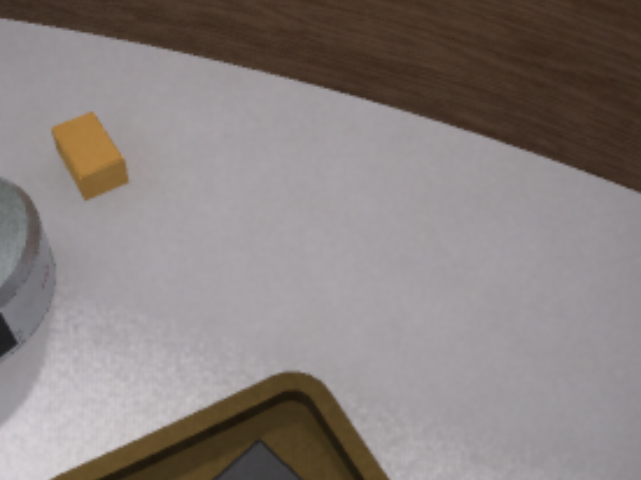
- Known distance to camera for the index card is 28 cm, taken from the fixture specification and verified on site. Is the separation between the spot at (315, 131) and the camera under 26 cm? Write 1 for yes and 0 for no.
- 0
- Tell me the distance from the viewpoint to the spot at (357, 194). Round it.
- 30 cm
